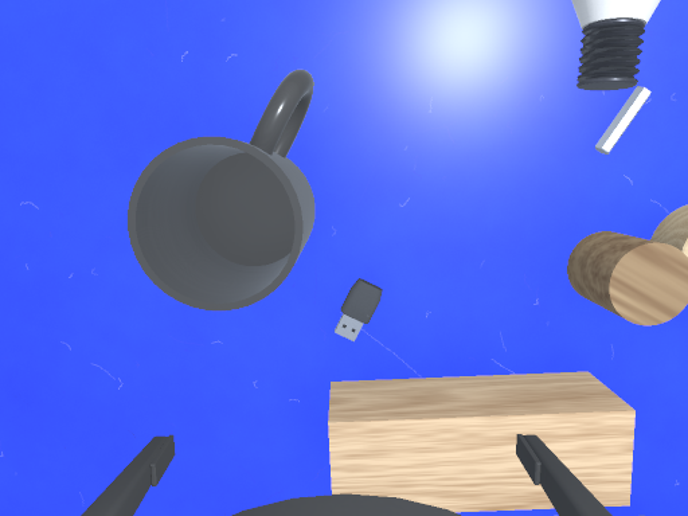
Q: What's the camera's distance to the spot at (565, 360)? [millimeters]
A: 279 mm
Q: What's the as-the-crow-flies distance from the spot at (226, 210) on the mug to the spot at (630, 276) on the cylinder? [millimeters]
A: 197 mm
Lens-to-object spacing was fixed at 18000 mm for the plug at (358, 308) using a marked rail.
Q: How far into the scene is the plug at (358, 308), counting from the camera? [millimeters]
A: It looks closer to 265 mm, so I'd double-check that 18000 mm.
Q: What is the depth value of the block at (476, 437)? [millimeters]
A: 237 mm
